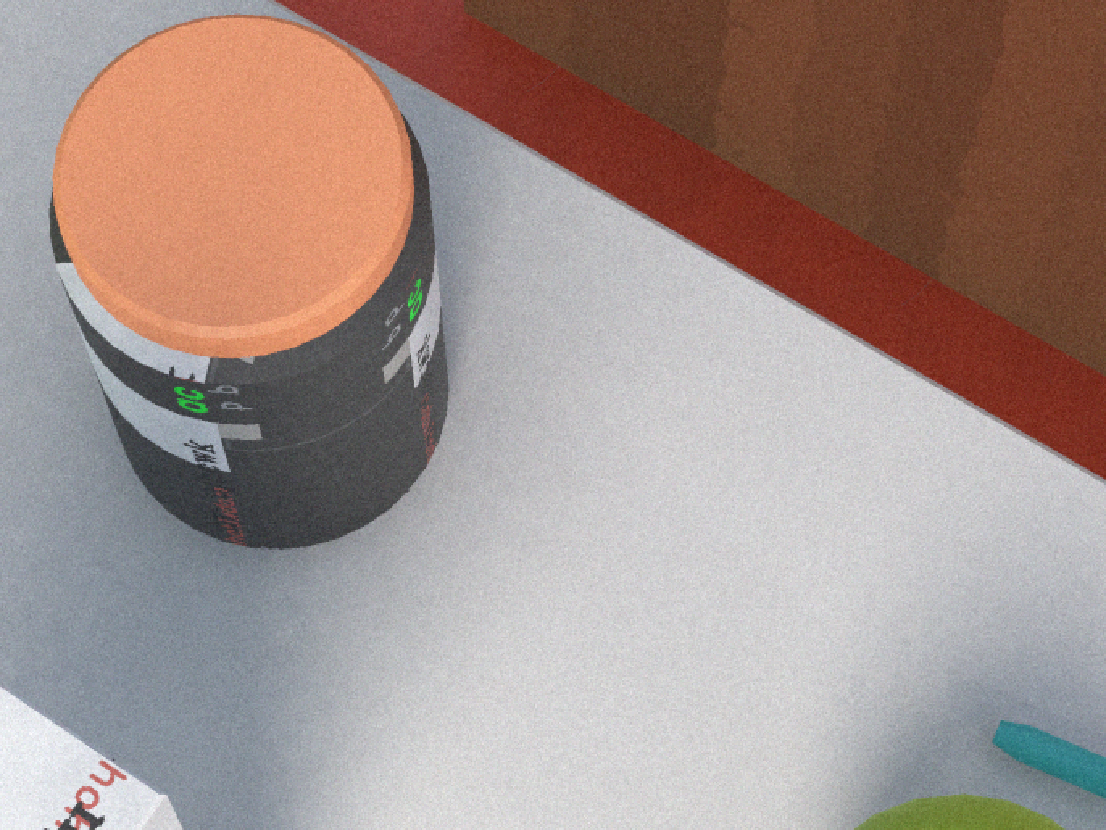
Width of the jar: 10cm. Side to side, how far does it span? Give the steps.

Physical size ≈ 10.0 cm, as given
No estimate is needed, so the answer is 10.0 cm.
